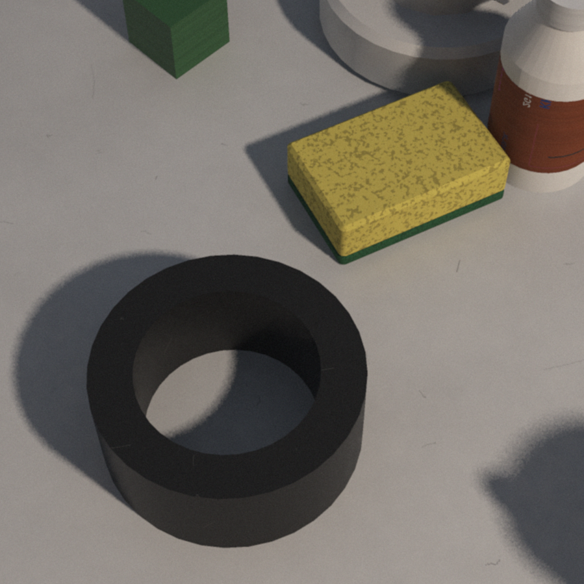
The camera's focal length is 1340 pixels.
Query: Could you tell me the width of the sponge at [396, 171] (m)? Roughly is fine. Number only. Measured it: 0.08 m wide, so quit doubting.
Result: 0.08
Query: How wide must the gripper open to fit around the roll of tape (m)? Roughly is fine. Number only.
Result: 0.14
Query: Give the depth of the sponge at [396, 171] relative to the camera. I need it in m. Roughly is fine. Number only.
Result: 0.79
